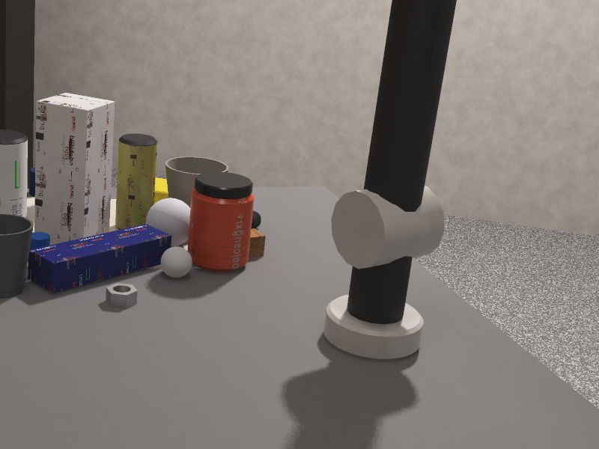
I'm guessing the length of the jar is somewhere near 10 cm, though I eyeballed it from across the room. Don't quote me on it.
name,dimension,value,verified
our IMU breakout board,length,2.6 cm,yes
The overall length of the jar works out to 13 cm.
